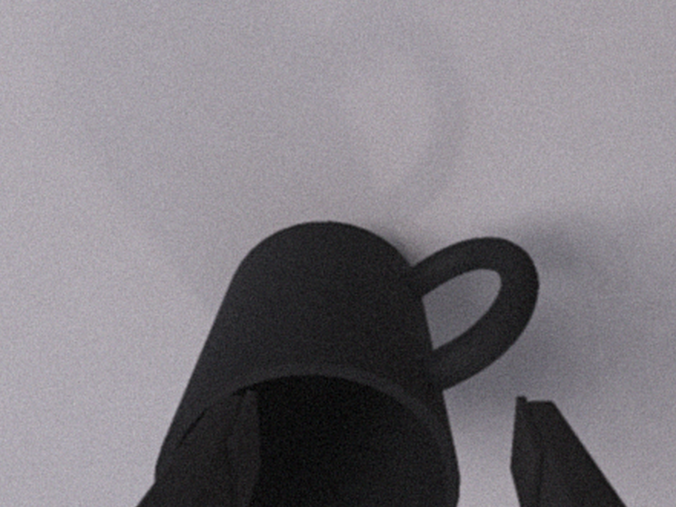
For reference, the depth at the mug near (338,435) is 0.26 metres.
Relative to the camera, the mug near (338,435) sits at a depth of 0.26 metres.
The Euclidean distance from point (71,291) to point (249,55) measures 0.12 metres.
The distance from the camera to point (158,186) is 0.25 metres.
